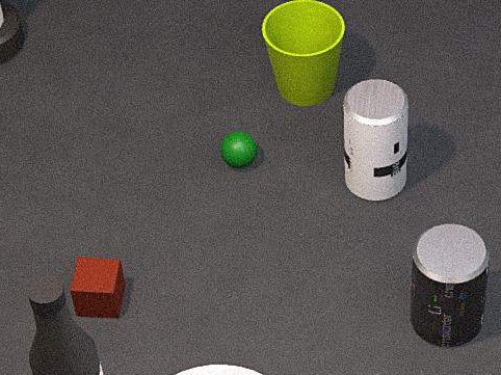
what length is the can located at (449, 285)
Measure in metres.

around 0.12 m

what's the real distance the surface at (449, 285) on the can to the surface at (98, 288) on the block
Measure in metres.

around 0.35 m

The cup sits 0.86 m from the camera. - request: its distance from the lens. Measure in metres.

0.86 m

